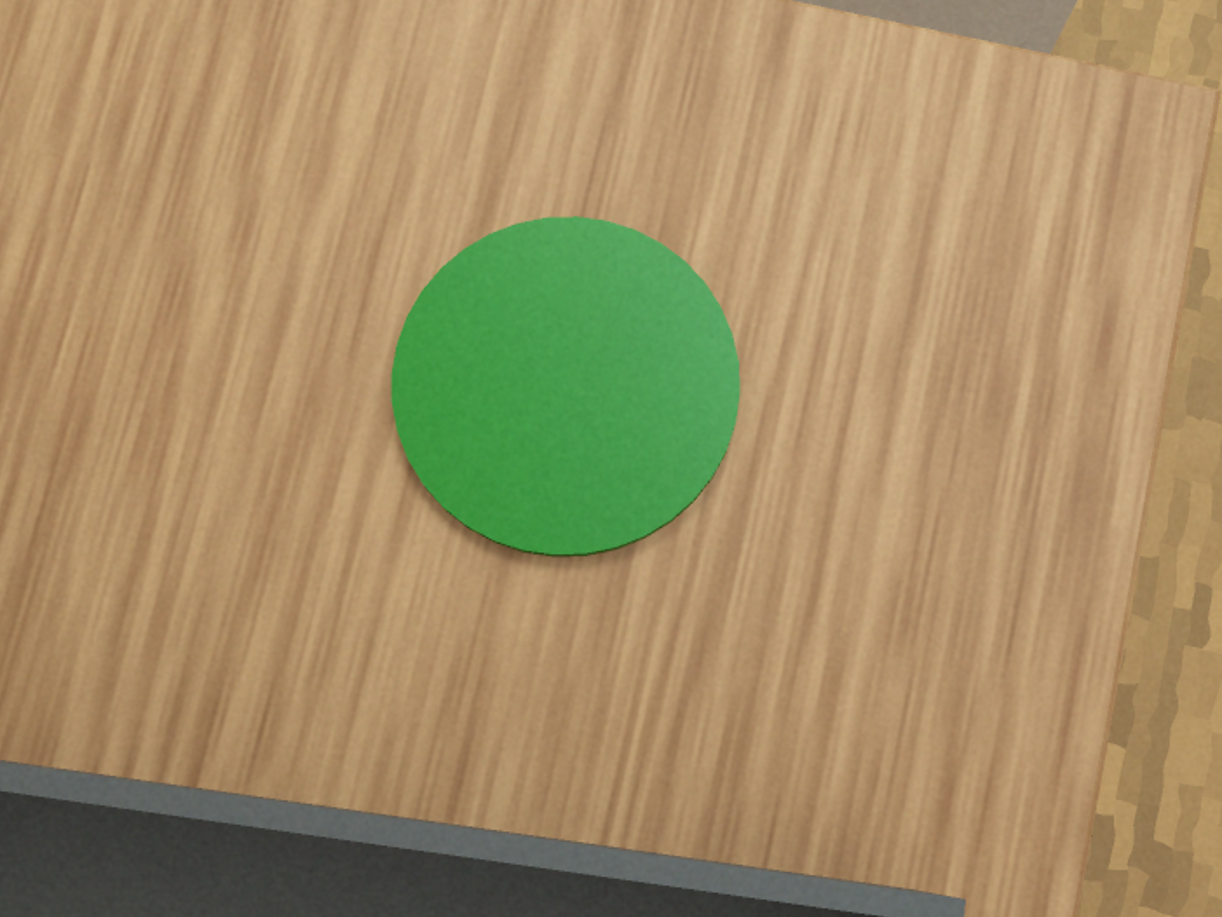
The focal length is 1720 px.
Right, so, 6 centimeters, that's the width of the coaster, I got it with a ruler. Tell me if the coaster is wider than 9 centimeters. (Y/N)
N
